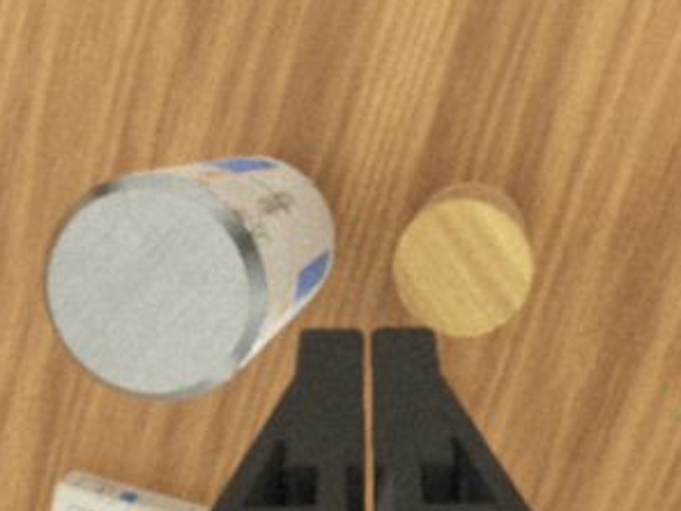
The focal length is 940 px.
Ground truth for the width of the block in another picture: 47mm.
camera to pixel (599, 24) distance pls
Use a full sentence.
The distance from the camera to pixel (599, 24) is 353mm.

